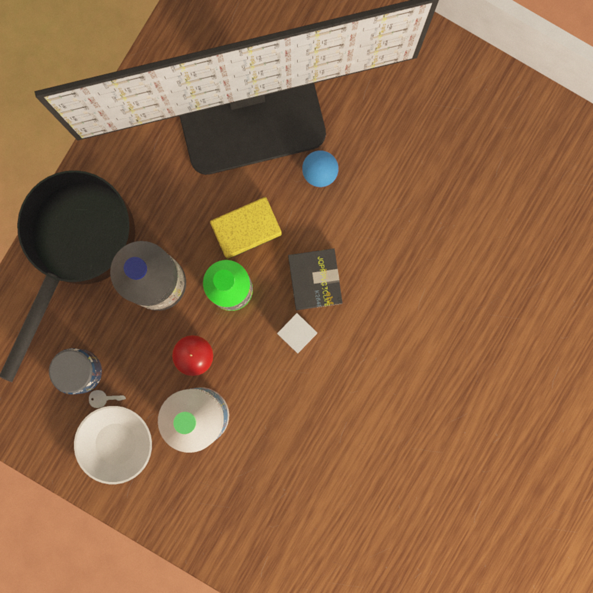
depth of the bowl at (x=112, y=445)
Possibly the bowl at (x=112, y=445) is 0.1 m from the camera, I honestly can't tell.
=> About 2.13 m
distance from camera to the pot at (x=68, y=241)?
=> About 2.14 m
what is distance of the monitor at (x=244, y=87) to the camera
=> About 1.96 m
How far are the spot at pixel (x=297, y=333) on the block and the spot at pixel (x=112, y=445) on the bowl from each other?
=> About 0.34 m
